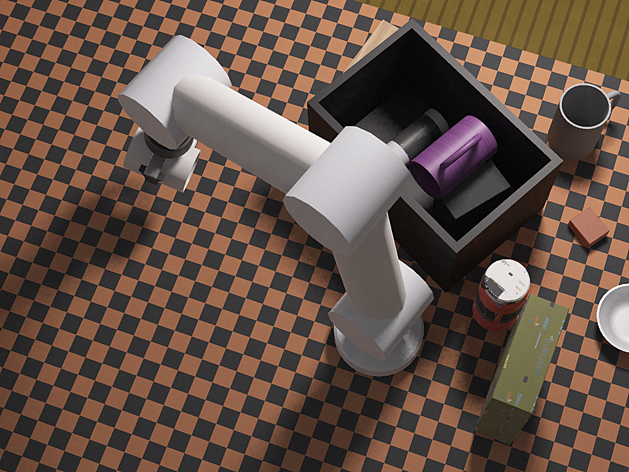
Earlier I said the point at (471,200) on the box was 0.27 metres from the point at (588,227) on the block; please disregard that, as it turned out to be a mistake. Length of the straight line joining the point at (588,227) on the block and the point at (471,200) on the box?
That's roughly 0.2 metres.
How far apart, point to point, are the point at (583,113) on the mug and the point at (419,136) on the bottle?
About 0.26 metres apart.
